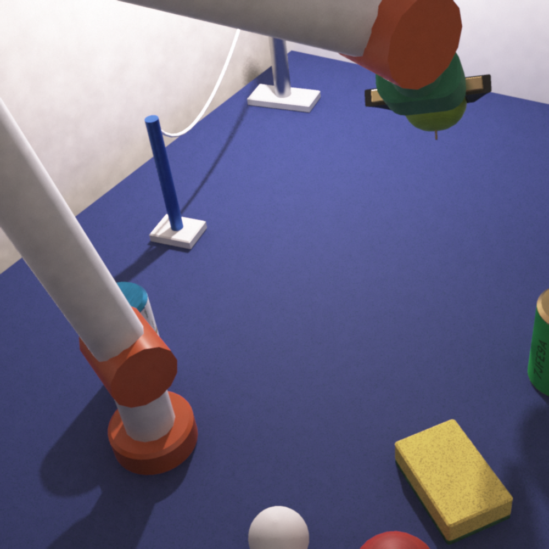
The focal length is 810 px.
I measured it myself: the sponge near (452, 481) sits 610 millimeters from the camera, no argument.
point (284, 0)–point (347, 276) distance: 432 millimeters
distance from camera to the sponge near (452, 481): 610 millimeters
